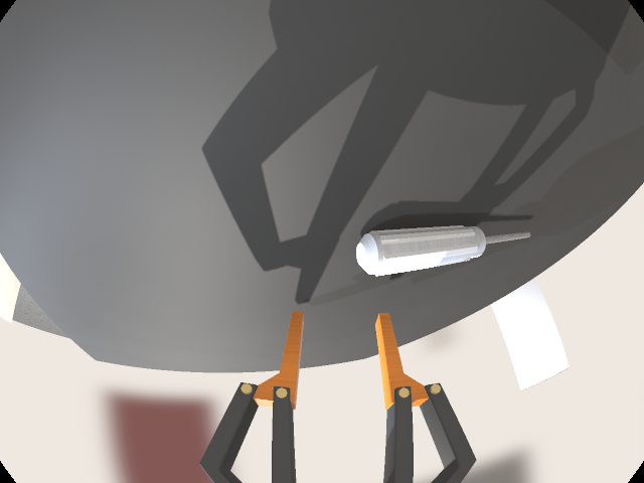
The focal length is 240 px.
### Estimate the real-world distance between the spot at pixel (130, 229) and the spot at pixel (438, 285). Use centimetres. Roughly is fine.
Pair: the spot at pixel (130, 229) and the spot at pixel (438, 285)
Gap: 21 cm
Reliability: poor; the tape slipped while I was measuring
18 cm.

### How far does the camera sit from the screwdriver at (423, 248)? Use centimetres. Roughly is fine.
8 cm.

